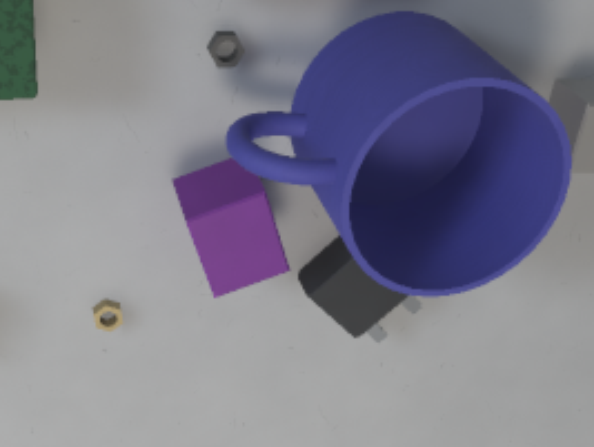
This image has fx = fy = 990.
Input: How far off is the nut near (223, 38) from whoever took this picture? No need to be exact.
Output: 41 cm, roughly.
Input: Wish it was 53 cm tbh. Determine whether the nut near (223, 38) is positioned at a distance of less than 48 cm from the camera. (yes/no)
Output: Yes.
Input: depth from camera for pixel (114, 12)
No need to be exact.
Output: Roughly 40 cm from the viewpoint.
